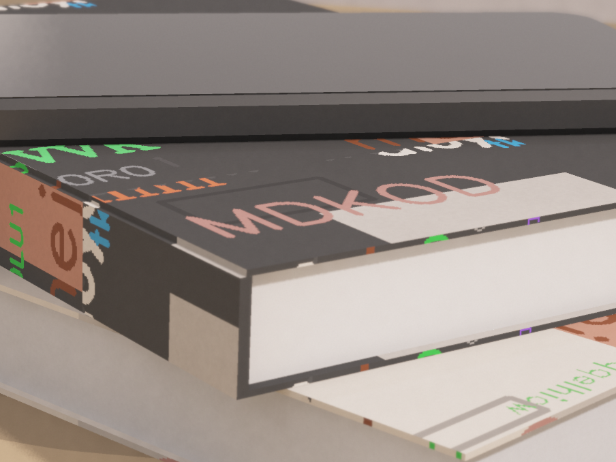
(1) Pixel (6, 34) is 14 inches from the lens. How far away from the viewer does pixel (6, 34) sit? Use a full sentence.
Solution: The camera sees pixel (6, 34) at a depth of 14 inches.
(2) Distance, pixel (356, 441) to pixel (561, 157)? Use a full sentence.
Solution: The segment joining pixel (356, 441) and pixel (561, 157) has a length of 3 inches.
